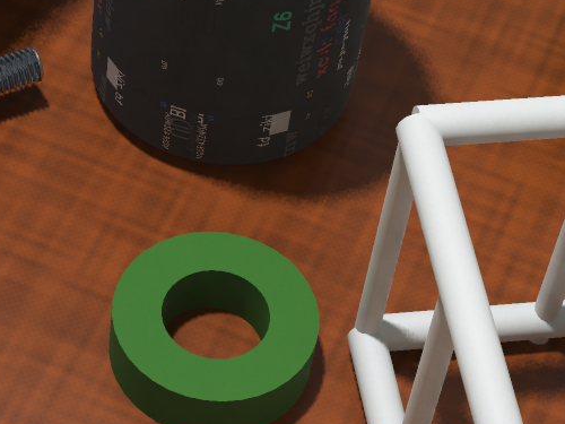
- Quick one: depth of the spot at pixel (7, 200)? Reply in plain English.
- Seen from the camera, the spot at pixel (7, 200) lies at a depth of 697 mm.
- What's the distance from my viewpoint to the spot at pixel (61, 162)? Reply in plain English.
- Along the camera's viewing axis, the spot at pixel (61, 162) is 709 mm out.
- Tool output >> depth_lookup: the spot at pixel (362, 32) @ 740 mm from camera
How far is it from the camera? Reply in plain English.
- The depth of the spot at pixel (362, 32) is 740 mm.
